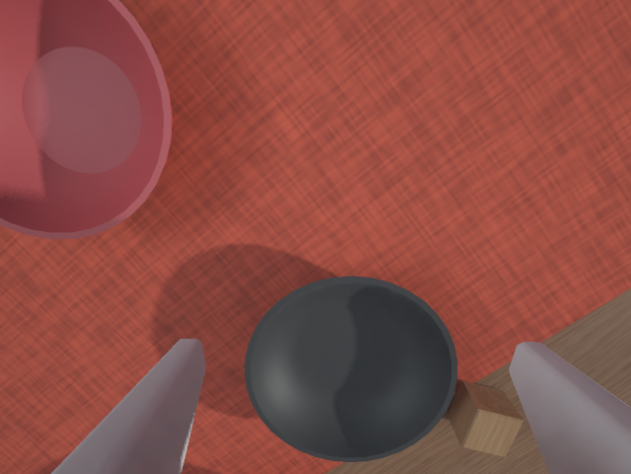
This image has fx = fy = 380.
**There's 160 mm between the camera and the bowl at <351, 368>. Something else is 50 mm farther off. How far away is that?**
210 mm

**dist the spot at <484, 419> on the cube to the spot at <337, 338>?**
Roughly 64 mm

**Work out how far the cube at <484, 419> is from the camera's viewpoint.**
Roughly 146 mm

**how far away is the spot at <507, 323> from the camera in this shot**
Roughly 156 mm

